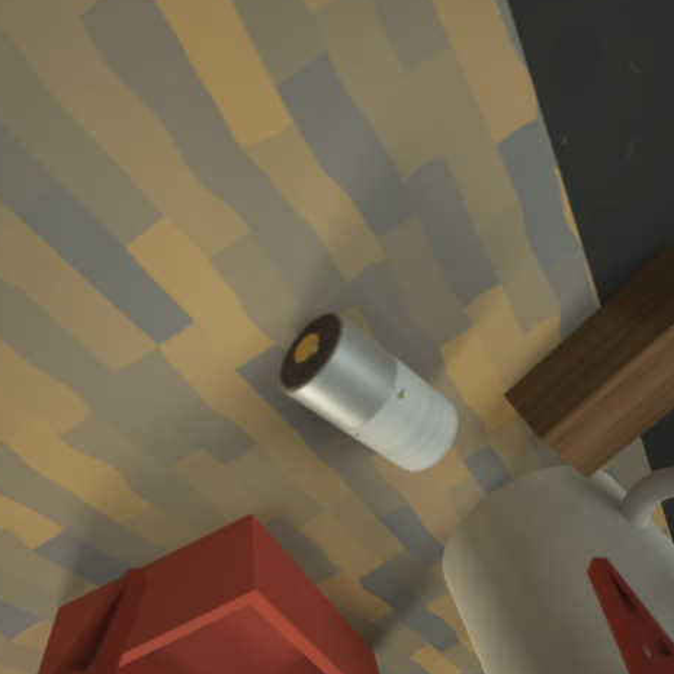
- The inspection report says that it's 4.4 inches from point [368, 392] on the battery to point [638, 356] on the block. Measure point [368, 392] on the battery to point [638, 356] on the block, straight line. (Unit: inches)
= 4.4
